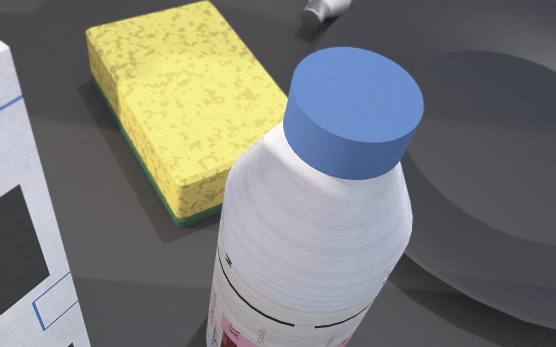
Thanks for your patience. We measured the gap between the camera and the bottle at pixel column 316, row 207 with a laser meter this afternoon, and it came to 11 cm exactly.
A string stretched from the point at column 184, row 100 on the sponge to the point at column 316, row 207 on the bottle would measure 11 cm.
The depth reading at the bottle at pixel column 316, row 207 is 11 cm.
